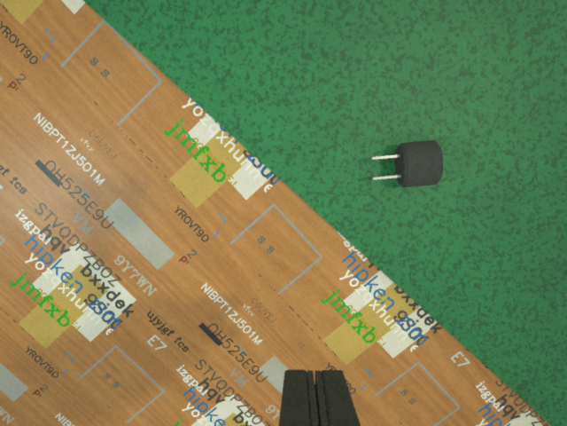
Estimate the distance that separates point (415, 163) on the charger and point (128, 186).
I'd say 19 centimetres.
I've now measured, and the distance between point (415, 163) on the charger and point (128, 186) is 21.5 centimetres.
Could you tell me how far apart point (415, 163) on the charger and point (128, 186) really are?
You said it's 21.5 centimetres.
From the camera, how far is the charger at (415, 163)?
The camera is 25 centimetres from the charger at (415, 163).
